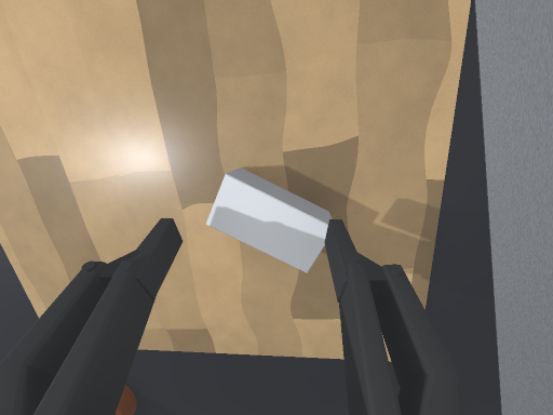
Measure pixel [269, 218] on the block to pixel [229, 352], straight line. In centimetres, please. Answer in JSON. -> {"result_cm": 17}
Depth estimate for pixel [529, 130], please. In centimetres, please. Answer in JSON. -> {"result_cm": 89}
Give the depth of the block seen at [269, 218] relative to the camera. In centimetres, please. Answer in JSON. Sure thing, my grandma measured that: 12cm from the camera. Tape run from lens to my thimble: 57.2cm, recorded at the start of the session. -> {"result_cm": 12}
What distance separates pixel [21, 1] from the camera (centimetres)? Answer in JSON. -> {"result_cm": 13}
